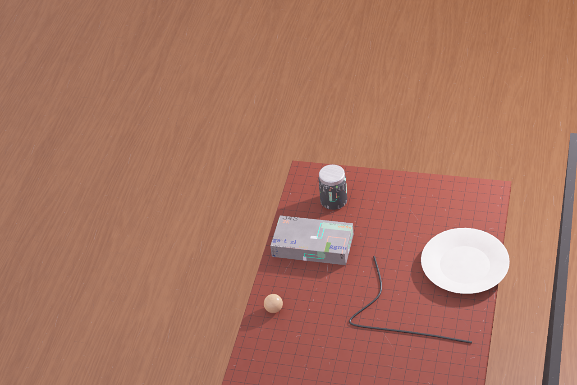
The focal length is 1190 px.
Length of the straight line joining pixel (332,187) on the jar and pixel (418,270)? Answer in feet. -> 1 ft
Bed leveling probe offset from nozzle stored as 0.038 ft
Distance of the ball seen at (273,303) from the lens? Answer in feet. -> 8.8 ft
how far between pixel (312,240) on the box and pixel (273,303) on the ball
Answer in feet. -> 0.7 ft
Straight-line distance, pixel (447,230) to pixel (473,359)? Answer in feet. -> 1.2 ft
